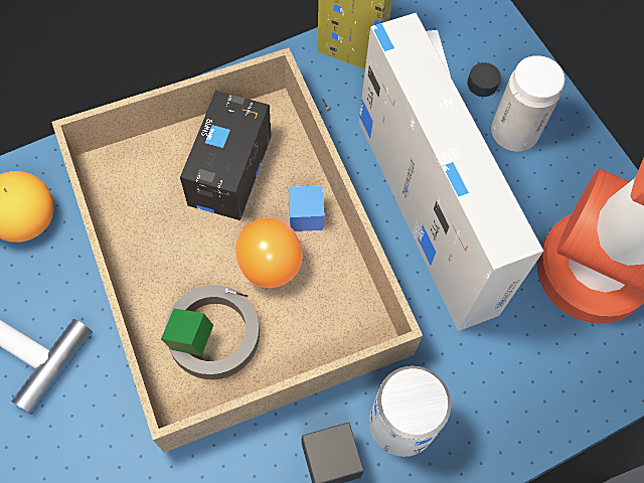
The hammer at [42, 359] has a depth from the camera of 92.3 cm.
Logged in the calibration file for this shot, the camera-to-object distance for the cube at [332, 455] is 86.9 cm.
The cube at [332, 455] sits 86.9 cm from the camera.
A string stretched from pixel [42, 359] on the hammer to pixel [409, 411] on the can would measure 41.1 cm.
